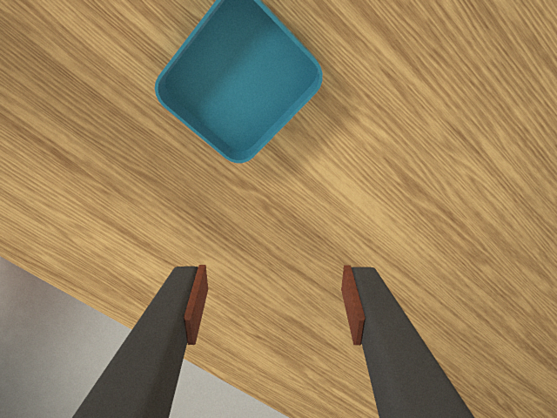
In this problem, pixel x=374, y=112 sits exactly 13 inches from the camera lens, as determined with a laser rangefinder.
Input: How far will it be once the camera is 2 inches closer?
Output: 11 inches
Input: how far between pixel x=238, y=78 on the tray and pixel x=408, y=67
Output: roughly 5 inches
